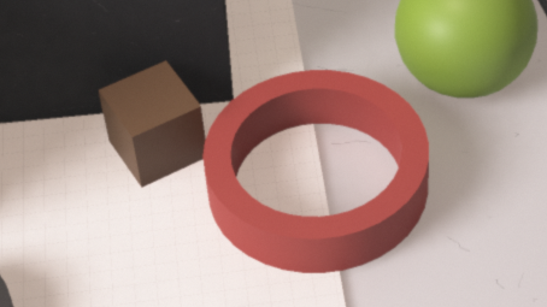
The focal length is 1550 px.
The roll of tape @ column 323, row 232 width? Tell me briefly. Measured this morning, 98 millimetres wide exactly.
98 millimetres wide.
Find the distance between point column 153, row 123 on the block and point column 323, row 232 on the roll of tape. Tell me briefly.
94 millimetres
